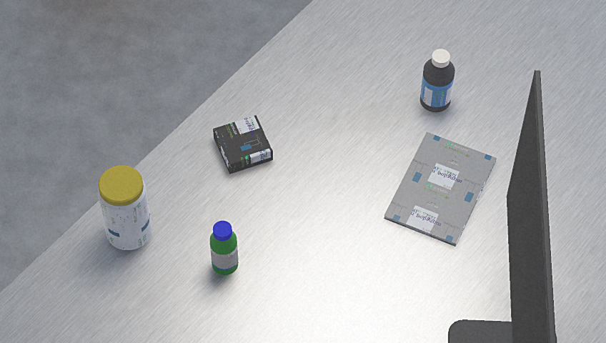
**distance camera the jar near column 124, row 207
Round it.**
~2.2 m.

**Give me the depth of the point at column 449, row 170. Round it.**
~2.4 m.

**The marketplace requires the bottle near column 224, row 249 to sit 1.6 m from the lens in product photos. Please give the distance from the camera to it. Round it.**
~2.3 m.

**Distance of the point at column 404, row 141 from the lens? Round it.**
~2.5 m.

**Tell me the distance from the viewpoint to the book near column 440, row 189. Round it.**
~2.4 m.

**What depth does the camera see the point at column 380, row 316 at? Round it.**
~2.3 m.

